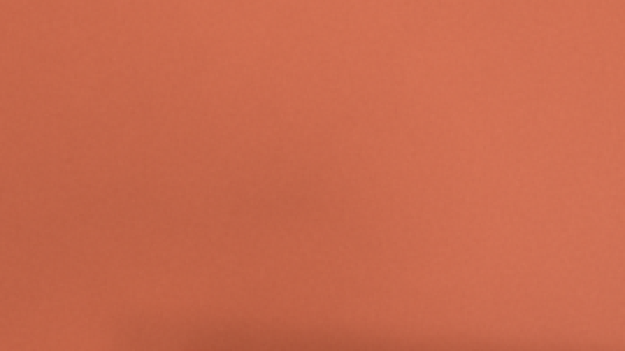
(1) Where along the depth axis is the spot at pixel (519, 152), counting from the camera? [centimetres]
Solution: The camera sees the spot at pixel (519, 152) at a depth of 21.4 cm.
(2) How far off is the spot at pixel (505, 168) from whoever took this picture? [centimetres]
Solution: The spot at pixel (505, 168) has a depth from the camera of 21.5 cm.
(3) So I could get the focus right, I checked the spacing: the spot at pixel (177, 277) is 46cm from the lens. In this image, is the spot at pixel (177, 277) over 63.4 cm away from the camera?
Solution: No
